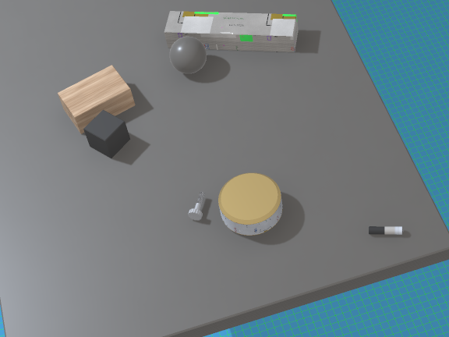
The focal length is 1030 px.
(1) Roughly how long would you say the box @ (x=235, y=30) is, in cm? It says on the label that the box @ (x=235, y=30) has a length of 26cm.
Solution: 26
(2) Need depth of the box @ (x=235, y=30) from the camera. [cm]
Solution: 199
